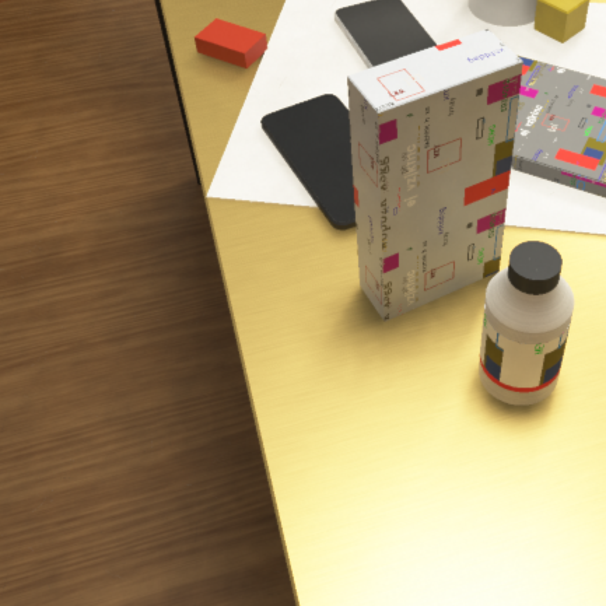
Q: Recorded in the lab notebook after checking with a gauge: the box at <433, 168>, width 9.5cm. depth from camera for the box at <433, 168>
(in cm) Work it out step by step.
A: Physical span ≈ 9.5 cm (from the question)
Edges: (353, 180), (509, 171)
Span in pixels = √((509 - 353)² + (180 - 171)²) = 156 px
Focal length ≈ 900 px
Depth = focal length · physical span / span in pixels = 900 · 9.5 / 156 = 54.8 cm
